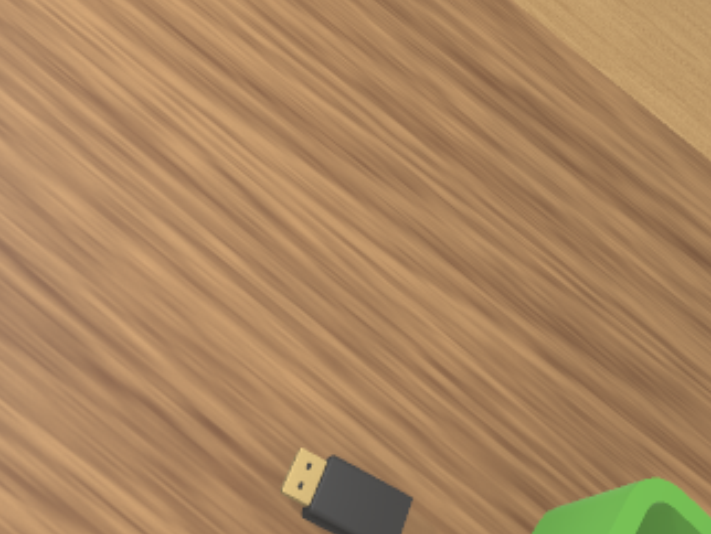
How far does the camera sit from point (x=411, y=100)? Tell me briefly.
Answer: About 33.1 cm from the camera.
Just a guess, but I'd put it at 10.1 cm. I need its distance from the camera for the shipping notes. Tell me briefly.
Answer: Depth: 33.1 cm.
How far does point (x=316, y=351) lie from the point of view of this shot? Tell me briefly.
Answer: Looks like 26.8 cm.
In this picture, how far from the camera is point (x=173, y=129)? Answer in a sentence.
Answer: It's 28.3 cm away.
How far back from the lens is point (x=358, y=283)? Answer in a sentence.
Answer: The camera is 28.5 cm from point (x=358, y=283).
